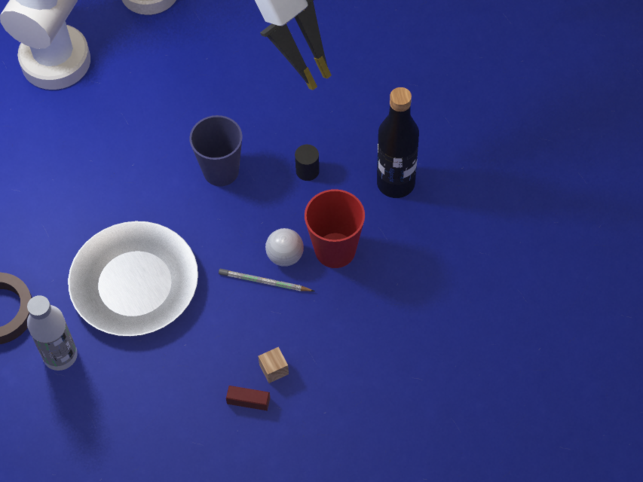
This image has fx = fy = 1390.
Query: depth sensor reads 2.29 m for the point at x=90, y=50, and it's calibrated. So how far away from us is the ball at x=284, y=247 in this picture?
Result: 2.04 m
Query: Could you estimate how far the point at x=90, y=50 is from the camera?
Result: 2.29 m
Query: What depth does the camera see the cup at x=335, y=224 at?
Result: 2.09 m
